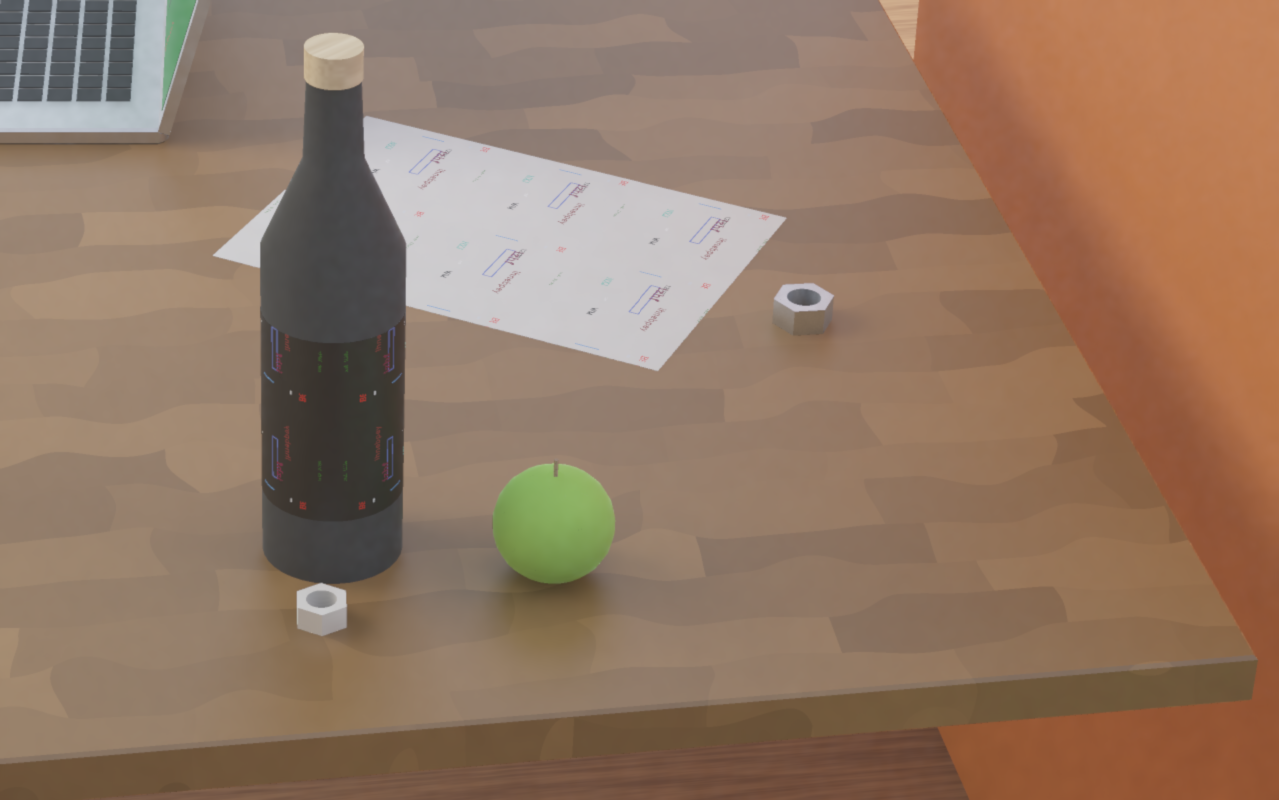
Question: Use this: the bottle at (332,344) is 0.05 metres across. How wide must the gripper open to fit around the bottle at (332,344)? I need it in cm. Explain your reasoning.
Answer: Physical size ~ 5.0 cm, as given
Answer: 5.0 cm
